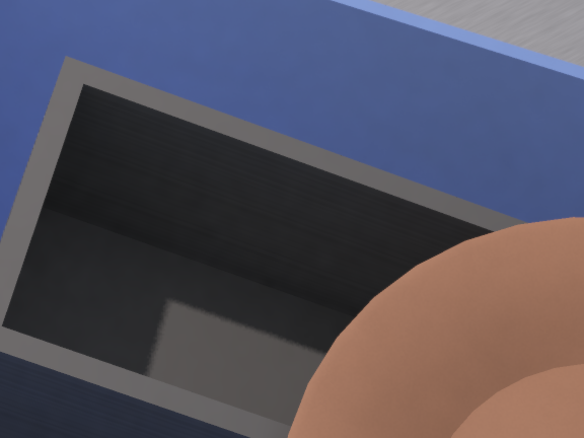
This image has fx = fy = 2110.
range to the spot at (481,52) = 69.3 cm.
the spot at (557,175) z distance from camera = 70.5 cm.
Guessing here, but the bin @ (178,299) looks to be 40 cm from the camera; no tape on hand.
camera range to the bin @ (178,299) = 66.9 cm.
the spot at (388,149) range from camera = 72.7 cm.
